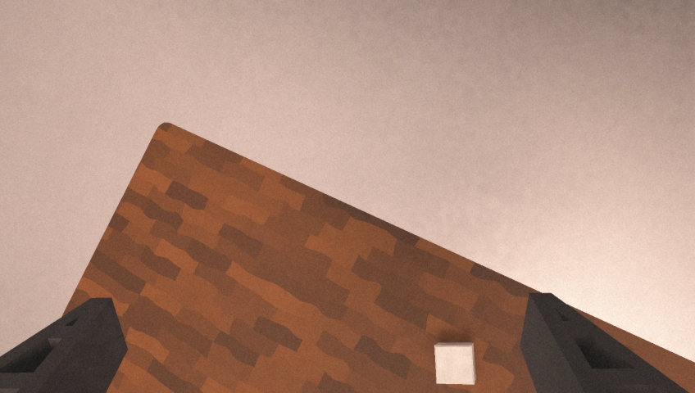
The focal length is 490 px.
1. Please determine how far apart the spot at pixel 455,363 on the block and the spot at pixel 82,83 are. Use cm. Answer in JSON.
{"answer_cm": 43.5}
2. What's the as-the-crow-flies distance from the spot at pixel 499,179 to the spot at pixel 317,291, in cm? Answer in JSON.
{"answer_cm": 15.8}
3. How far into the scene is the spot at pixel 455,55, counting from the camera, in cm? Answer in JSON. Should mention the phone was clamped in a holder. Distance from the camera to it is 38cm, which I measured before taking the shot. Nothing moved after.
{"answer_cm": 38}
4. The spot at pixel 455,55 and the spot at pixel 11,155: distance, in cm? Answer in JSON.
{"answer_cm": 44.8}
